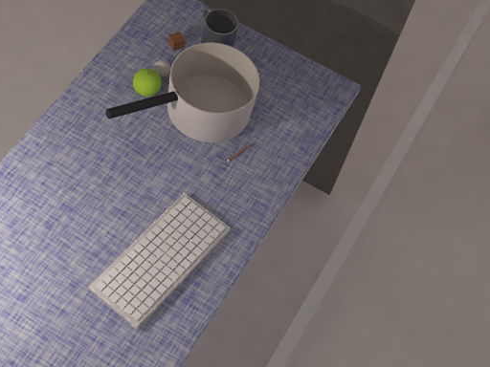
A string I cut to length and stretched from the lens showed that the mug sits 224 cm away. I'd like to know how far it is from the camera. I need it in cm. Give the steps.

Depth: about 224.0 cm (given)
Answer: 224.0 cm
